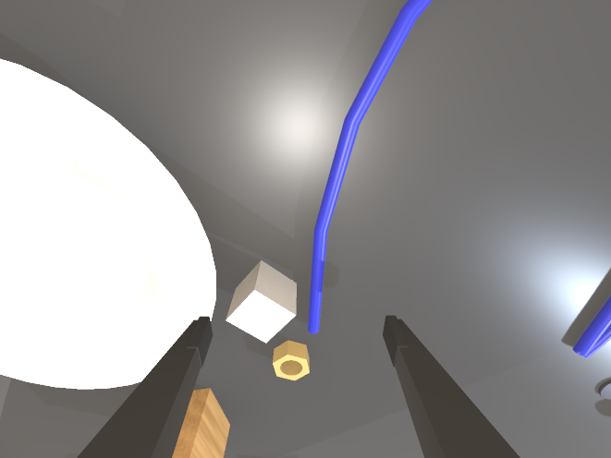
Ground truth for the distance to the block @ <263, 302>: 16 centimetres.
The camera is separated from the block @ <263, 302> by 16 centimetres.
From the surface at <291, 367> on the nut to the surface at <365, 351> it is 5.6 centimetres.
